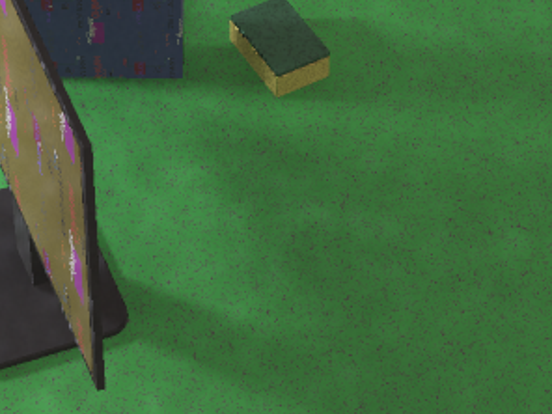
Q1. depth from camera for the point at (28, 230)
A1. 2.29 metres

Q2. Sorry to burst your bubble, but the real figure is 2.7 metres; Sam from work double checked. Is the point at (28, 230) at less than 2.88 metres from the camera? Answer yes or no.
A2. Yes

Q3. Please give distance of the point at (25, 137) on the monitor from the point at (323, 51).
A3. 0.62 metres

